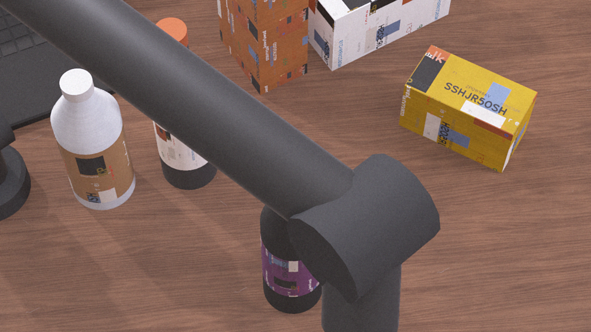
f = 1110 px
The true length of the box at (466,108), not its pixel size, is 136 millimeters.
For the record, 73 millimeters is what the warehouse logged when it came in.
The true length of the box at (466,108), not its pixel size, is 73 millimeters.
